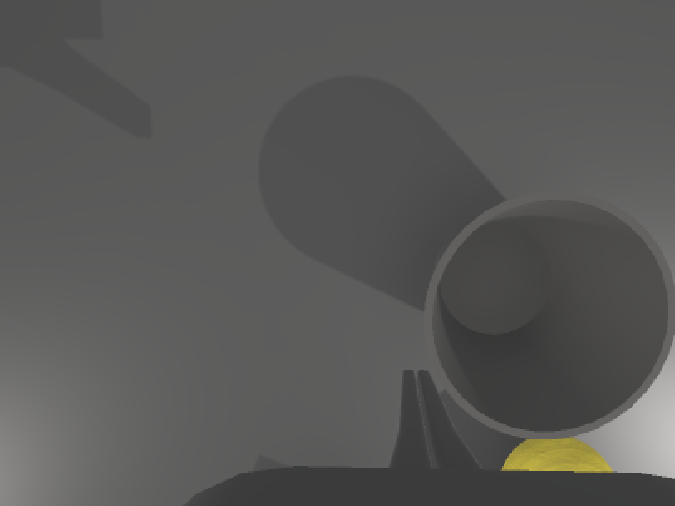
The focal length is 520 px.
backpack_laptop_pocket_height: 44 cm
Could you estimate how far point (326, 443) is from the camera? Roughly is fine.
28 cm
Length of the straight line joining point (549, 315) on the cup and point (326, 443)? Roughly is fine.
13 cm
